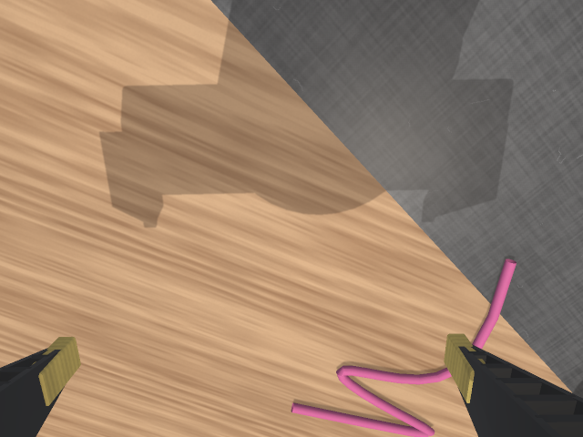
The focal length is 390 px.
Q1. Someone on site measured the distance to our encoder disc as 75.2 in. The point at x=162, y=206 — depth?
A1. 6.4 in.

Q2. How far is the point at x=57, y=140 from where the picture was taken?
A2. 6 in.

